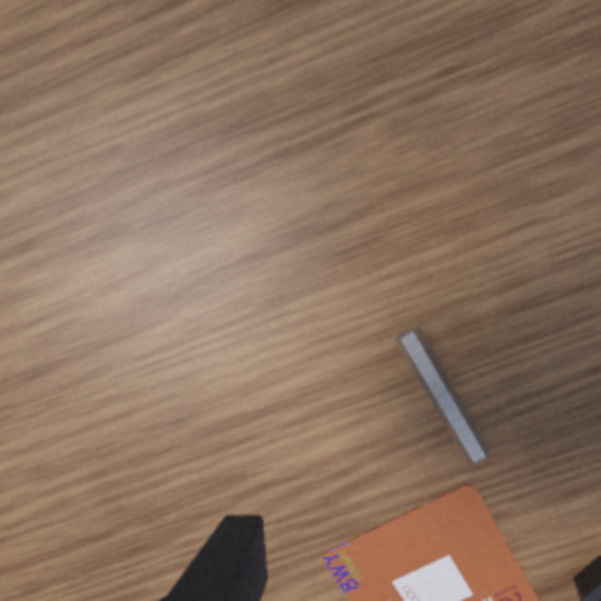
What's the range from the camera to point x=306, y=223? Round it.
Maybe 15 cm.
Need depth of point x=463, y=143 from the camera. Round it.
14 cm or so.
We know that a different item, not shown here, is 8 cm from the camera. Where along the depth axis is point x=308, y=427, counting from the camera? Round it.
Close to 16 cm.
